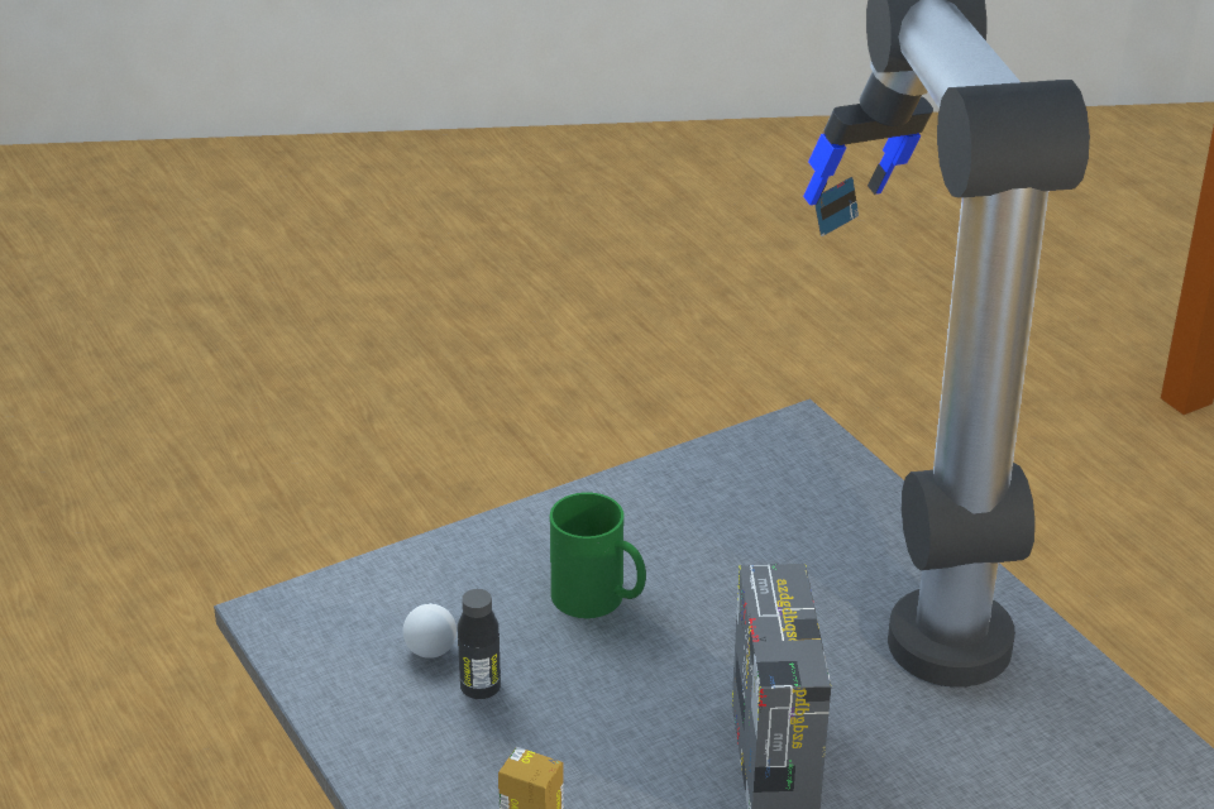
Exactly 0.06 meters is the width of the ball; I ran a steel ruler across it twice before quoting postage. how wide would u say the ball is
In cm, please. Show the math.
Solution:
Physical span ≈ 6.0 cm (your figure)
No estimate is needed, so the answer is 6.0 cm.
